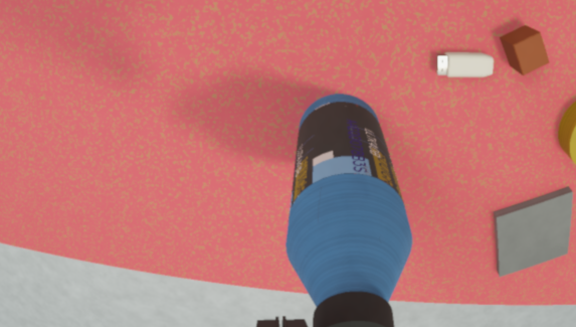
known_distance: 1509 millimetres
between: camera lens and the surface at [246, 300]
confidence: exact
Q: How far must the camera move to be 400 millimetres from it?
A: 1109 millimetres
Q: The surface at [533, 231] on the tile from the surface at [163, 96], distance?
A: about 366 millimetres
